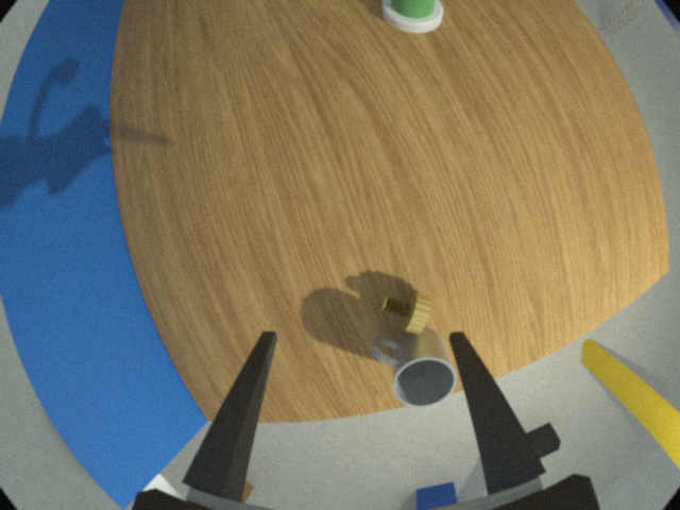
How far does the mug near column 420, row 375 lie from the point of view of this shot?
Approximately 315 millimetres
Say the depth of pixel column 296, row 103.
Approximately 307 millimetres
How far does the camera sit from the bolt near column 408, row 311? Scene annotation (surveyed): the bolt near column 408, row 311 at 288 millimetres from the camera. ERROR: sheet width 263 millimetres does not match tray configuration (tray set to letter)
288 millimetres
